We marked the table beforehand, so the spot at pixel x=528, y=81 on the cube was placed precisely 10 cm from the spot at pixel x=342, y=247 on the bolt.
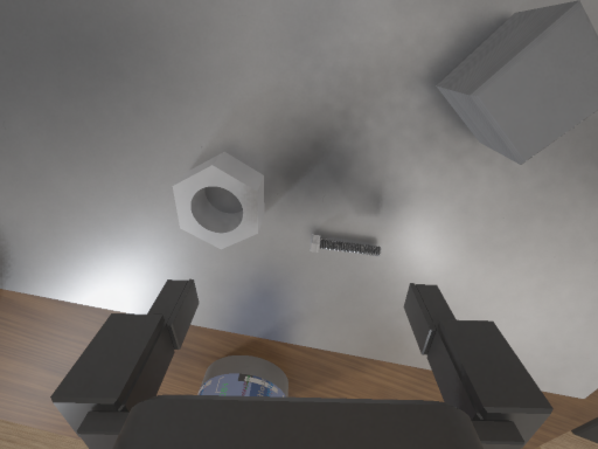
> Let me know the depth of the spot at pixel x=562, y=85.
9.2 cm.
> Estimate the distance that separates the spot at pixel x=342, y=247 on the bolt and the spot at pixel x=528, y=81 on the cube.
10 cm
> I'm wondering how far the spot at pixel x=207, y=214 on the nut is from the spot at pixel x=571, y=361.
I get 26.4 cm.
